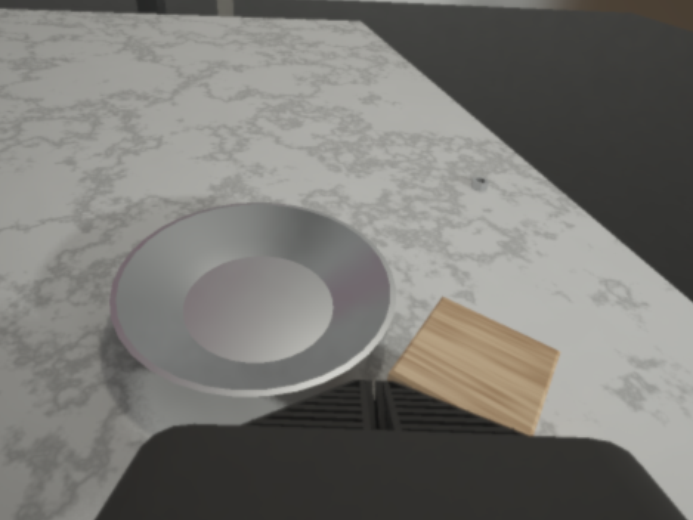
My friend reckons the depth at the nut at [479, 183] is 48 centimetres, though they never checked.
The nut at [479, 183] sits 39 centimetres from the camera.
